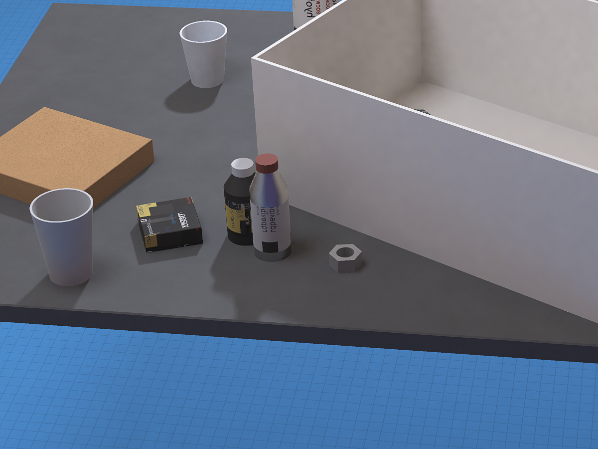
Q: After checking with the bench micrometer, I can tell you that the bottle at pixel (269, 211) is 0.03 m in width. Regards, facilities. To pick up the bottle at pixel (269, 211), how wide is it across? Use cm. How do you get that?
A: Physical size ≈ 3.0 cm (as stated)
So the width is 3.0 cm.
